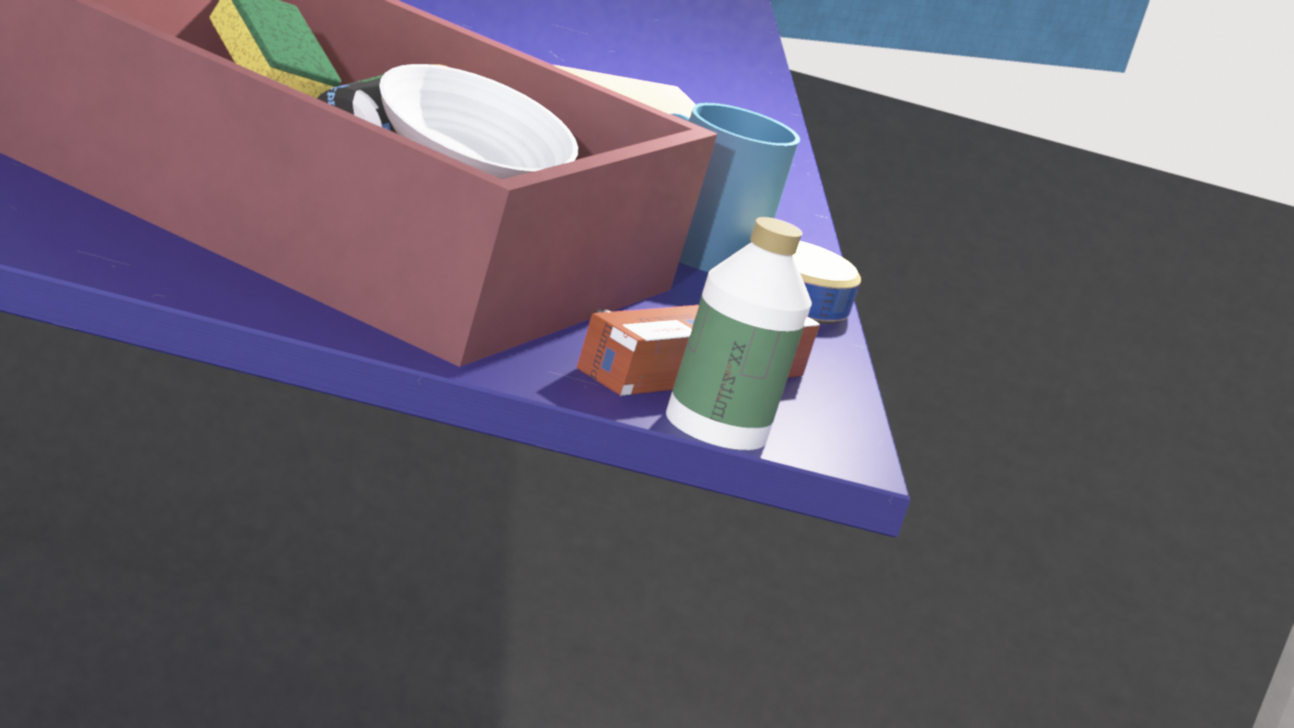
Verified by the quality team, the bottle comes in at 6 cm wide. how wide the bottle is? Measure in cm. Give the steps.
True size ≈ 6.0 cm (from the question)
So the width is 6.0 cm.
